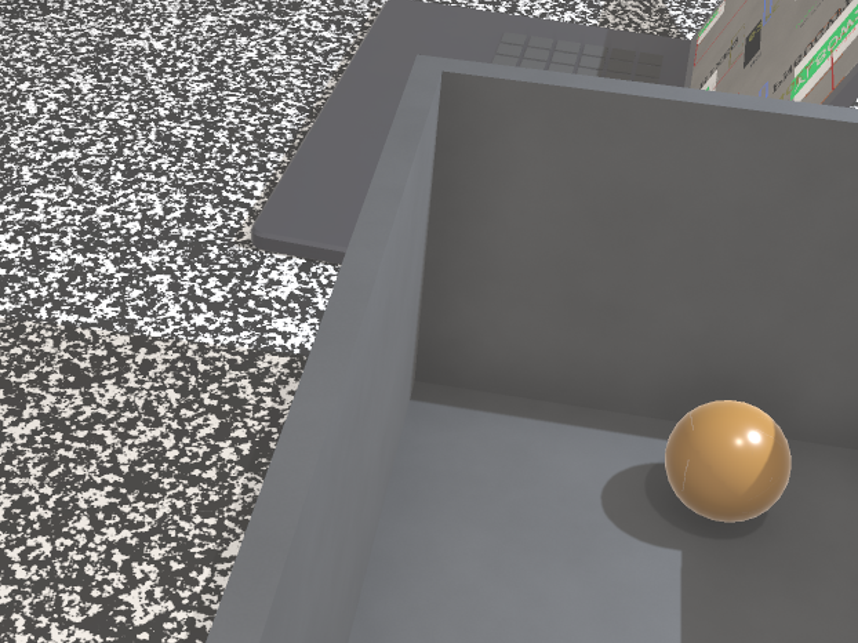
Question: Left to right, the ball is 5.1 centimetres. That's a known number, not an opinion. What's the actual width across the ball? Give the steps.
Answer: Physical size = 5.1 cm (as stated)
Answer: 5.1 cm
